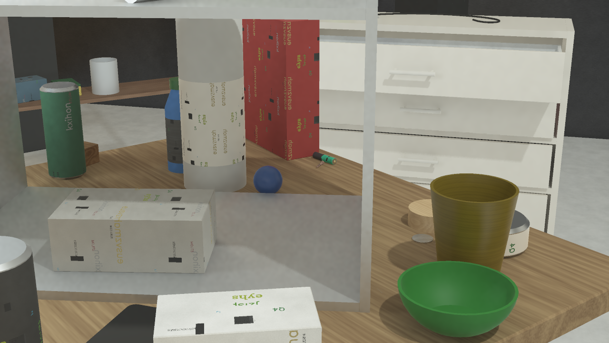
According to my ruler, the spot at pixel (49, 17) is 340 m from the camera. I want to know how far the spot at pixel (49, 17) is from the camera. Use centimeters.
It looks closer to 342.2 centimeters, so I'd double-check that 340 m.
